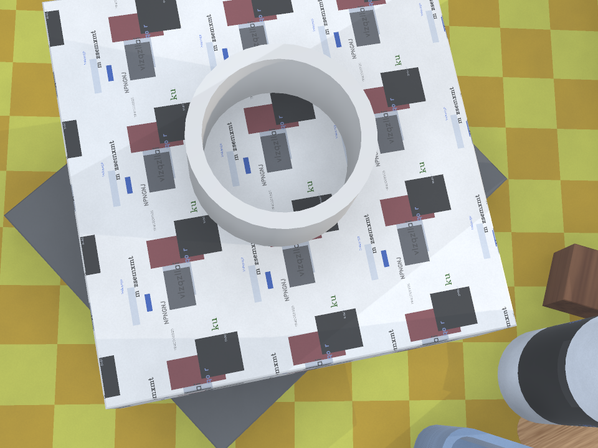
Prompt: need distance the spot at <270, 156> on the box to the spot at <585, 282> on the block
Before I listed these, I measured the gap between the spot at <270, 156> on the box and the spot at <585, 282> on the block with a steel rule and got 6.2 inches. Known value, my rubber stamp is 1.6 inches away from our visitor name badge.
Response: Straight line: 6.2 inches.

